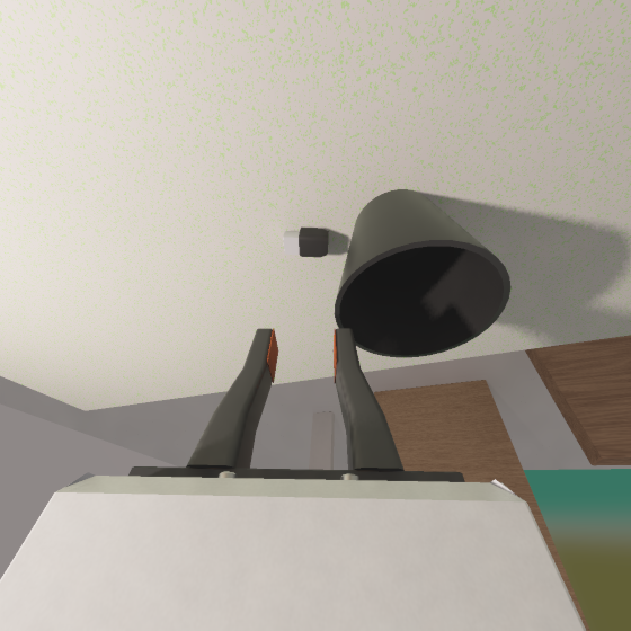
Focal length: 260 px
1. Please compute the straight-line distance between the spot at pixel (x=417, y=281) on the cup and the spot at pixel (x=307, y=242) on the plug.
roughly 3.7 inches
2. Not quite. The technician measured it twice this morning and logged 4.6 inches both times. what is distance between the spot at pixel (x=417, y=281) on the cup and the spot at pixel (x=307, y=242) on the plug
I'll go with the given 4.6 inches.
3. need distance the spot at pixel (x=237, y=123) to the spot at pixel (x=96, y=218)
I get 7.6 inches.
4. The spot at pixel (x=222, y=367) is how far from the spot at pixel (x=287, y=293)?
9.7 inches
